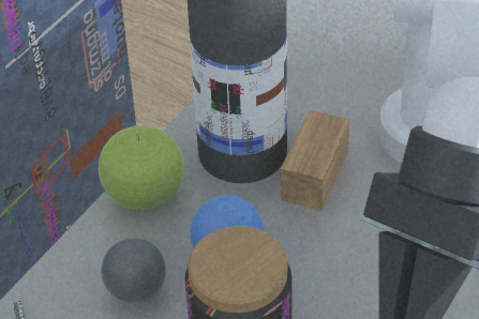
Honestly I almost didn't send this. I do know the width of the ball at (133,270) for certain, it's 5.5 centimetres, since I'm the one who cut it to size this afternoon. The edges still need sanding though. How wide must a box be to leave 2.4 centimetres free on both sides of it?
10.3 centimetres
